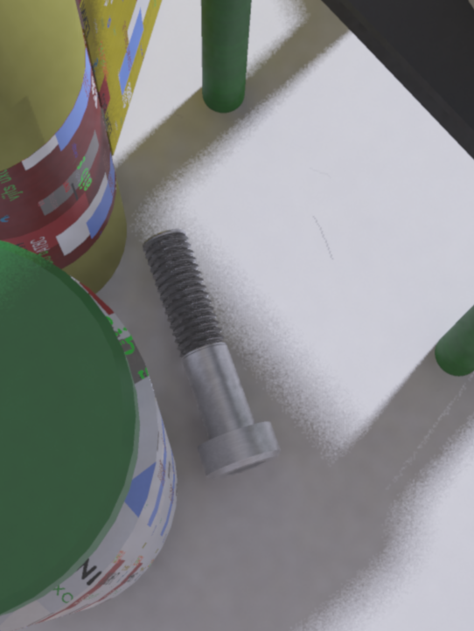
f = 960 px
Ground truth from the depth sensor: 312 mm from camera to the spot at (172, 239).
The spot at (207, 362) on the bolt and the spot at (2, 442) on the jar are 137 mm apart.
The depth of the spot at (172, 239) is 312 mm.
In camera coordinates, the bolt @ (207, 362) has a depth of 301 mm.
